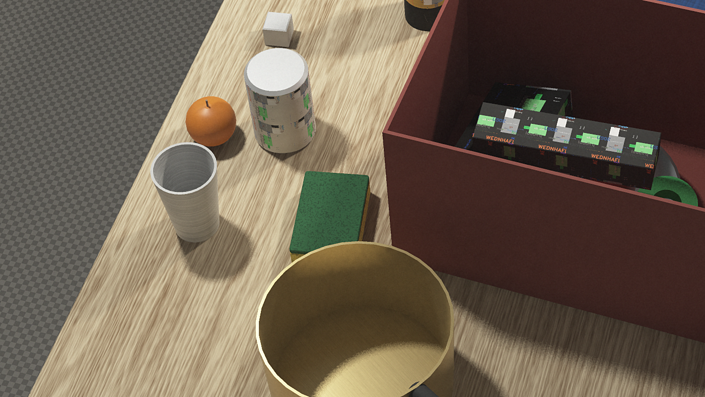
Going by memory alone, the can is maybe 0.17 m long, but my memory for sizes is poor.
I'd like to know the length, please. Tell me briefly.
The span of the can along its longest direction is 0.13 m.

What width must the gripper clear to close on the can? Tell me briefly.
For the can, the width is 0.07 m.

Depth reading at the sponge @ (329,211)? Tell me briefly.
The range from the camera to the sponge @ (329,211) is 1.84 m.

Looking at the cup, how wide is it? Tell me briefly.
The cup measures 0.07 m across.

